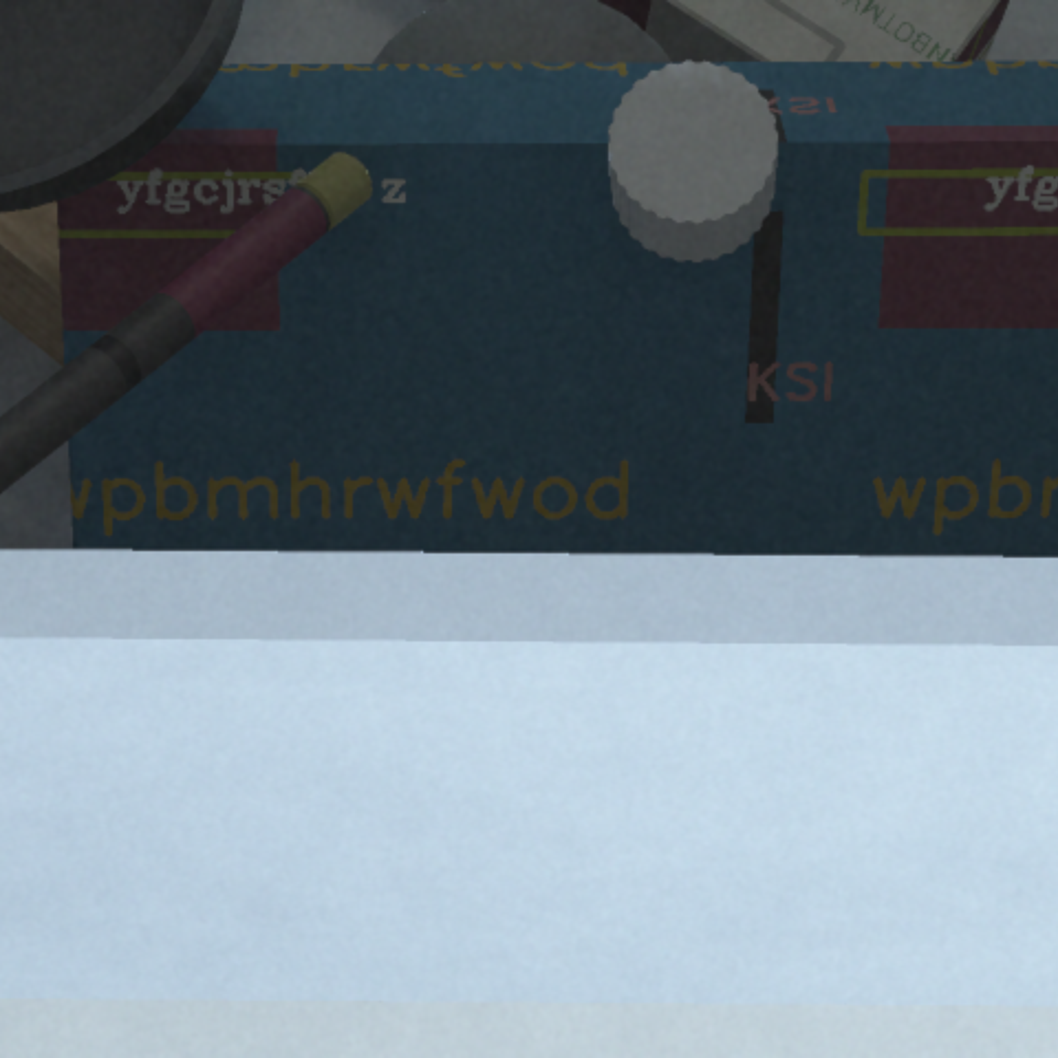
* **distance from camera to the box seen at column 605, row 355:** 60.4 centimeters
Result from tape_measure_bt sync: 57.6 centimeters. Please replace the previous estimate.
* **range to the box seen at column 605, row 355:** 57.6 centimeters
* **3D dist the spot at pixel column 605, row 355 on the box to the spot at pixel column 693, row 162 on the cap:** 4.9 centimeters
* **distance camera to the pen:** 53.1 centimeters
